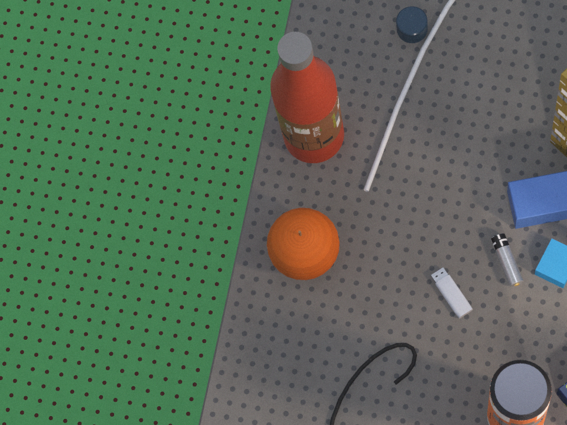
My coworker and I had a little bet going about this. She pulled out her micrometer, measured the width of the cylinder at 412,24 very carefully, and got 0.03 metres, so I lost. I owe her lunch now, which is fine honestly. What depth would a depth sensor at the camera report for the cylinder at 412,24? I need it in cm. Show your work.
Actual size ≈ 3.0 cm (from the question)
Endpoints: (396, 24), (427, 24)
Apparent size = 427 - 396 = 31 px
Focal length ≈ 1830 px
Depth = focal length × actual size / apparent size = 1830 × 3.0 / 31 = 177.1 cm
